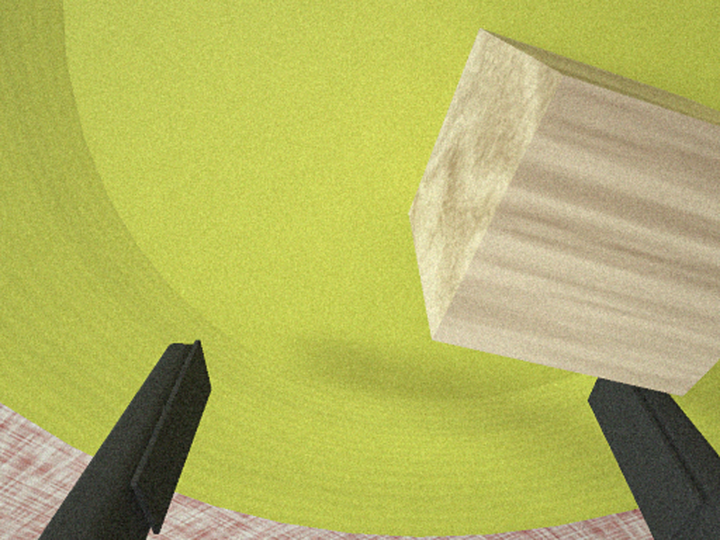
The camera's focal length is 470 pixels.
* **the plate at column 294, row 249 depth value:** 10.6 centimetres.
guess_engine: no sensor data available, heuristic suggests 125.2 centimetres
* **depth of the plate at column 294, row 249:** 10.6 centimetres.
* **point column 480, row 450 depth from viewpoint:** 13.8 centimetres.
